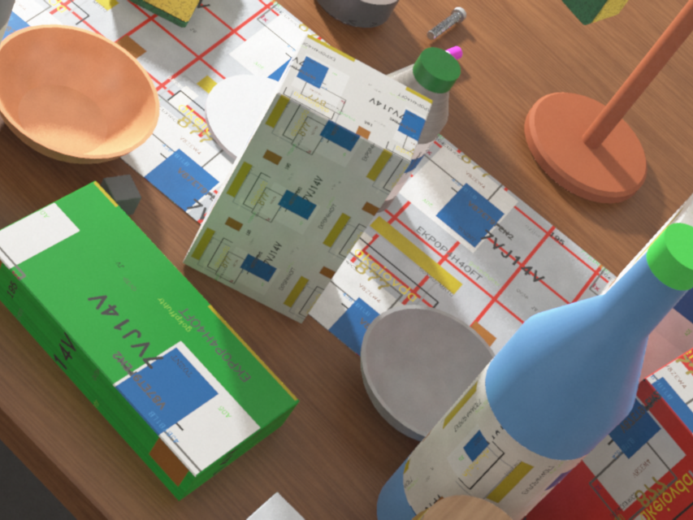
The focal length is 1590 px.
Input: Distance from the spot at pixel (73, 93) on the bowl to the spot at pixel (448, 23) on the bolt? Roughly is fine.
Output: 14 inches
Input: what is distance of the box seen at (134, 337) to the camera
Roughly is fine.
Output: 38 inches
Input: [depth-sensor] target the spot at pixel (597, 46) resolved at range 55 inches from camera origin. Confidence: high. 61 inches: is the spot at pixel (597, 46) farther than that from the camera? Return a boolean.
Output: false
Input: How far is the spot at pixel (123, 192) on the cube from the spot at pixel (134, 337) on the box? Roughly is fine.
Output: 5 inches
